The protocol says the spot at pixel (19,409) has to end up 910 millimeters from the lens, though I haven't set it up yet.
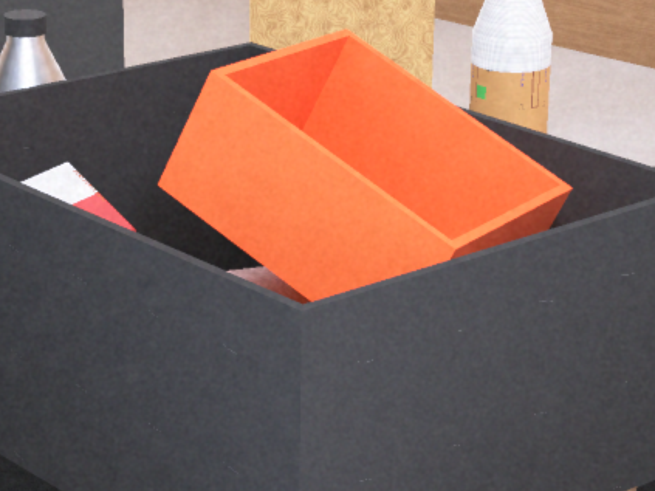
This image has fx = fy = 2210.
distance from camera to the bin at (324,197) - 1140 millimeters
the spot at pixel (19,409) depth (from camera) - 1251 millimeters
